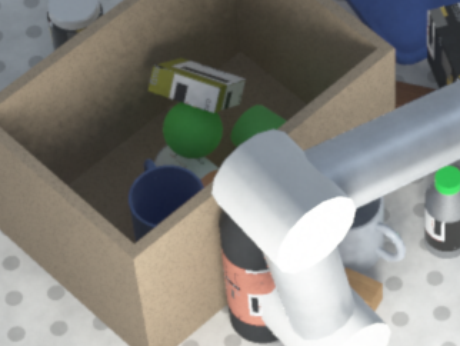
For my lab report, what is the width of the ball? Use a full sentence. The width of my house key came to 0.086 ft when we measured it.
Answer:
Measured across, the ball comes to 0.2 ft.
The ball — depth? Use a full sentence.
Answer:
The distance between the lens and the ball is 8.3 ft.
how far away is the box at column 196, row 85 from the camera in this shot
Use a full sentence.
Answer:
In camera coordinates, the box at column 196, row 85 has a depth of 8.2 ft.
